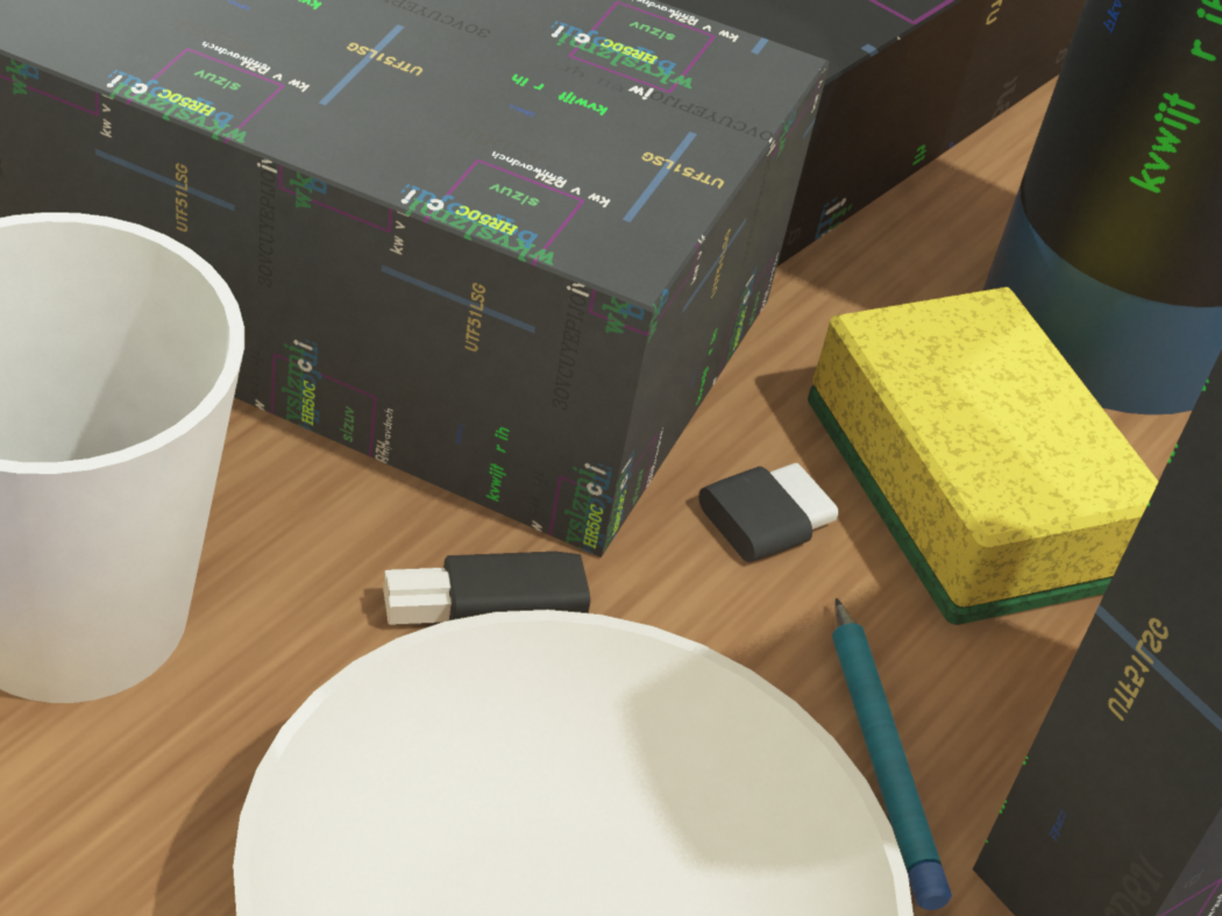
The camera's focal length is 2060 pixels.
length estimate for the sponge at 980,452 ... 9 centimetres
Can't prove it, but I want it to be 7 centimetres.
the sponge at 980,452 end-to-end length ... 9 centimetres
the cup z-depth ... 49 centimetres
